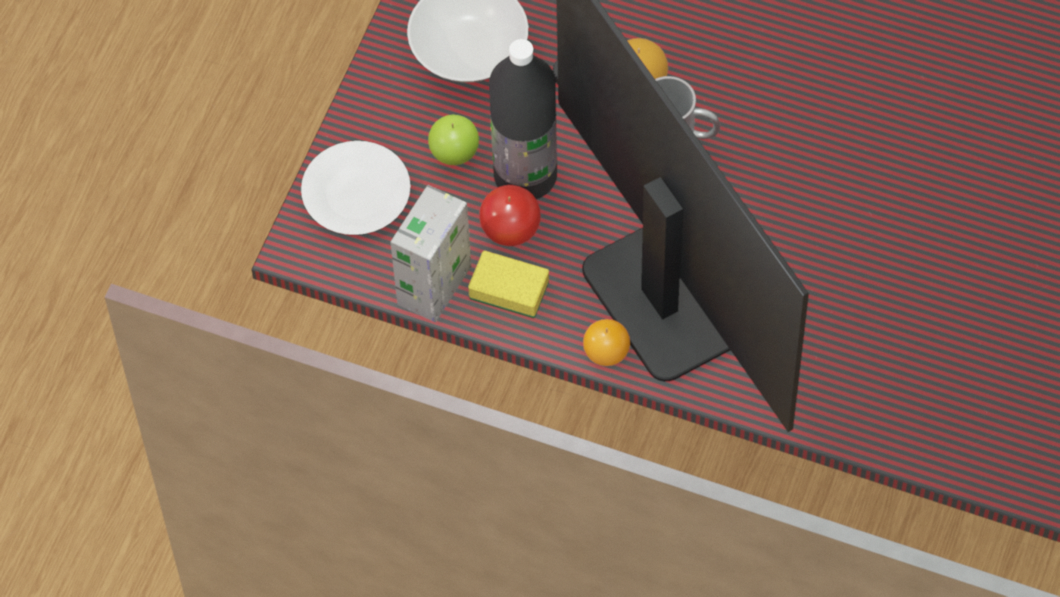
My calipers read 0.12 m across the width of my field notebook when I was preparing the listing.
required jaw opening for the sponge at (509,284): 0.07 m
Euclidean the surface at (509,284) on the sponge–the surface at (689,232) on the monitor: 0.32 m
